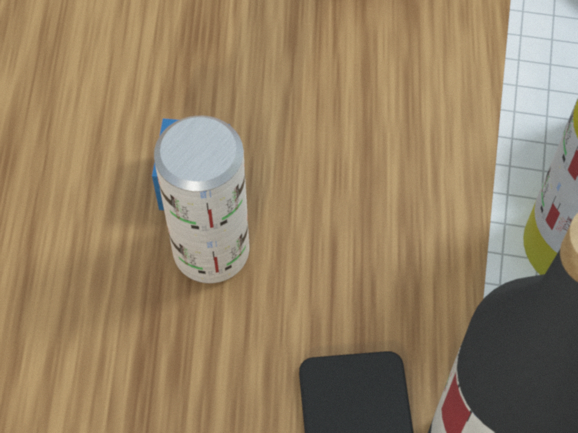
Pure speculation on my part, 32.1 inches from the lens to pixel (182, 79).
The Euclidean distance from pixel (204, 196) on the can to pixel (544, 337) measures 9.3 inches.
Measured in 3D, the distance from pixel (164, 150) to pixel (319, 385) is 7.3 inches.
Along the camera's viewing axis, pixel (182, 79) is 32.6 inches out.
